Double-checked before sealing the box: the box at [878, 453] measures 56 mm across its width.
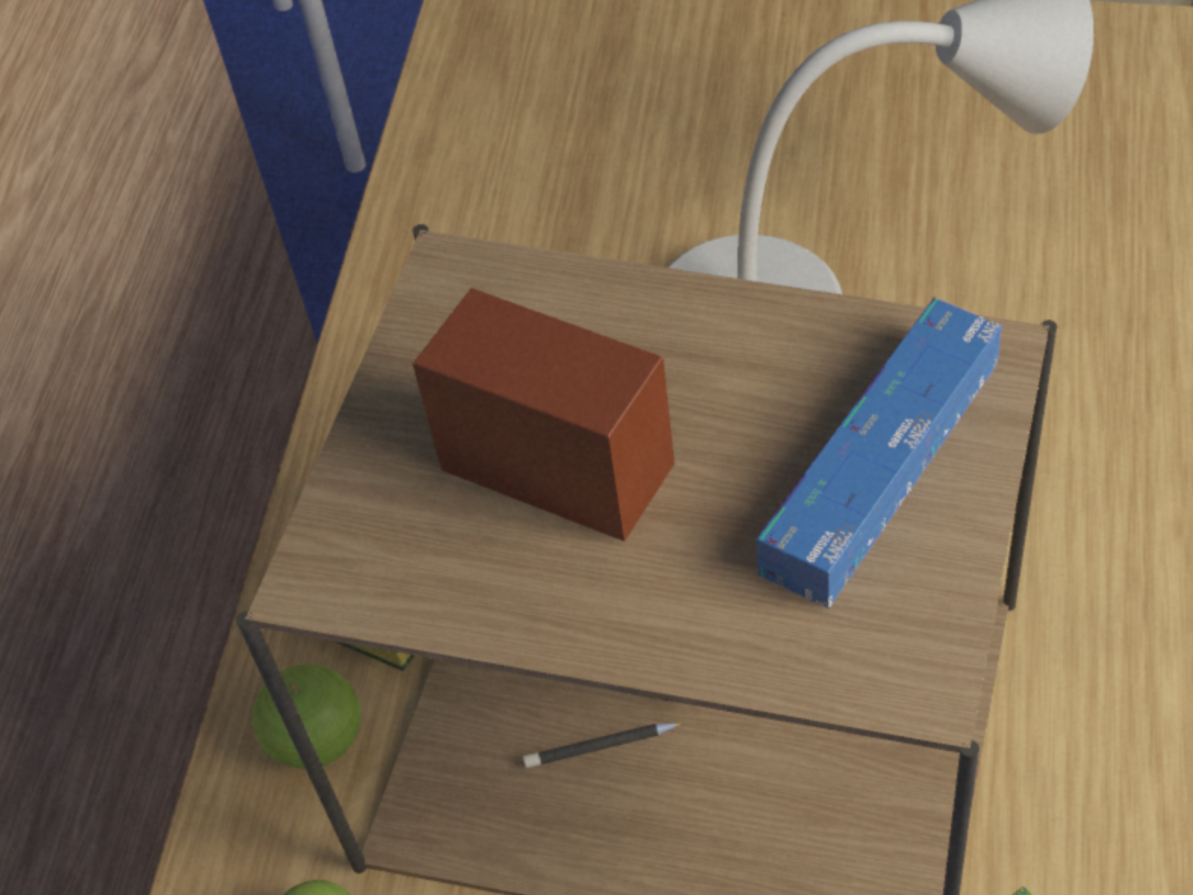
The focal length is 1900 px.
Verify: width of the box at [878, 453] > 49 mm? yes
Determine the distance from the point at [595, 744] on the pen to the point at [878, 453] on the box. Straight line: 409 mm.
